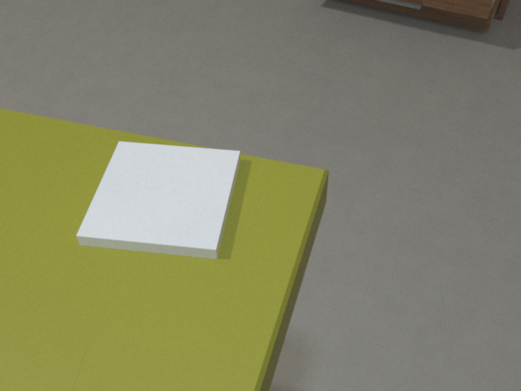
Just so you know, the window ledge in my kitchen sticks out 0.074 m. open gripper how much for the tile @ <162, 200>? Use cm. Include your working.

Distance ≈ 30.7 cm
Endpoints: (96, 191), (229, 205)
Size in pixels = sqrt((229 - 96)^2 + (205 - 191)^2) = 134 px
Focal length ≈ 600 px
Real size = distance * size in pixels / focal length = 30.7 * 134 / 600 = 6.9 cm
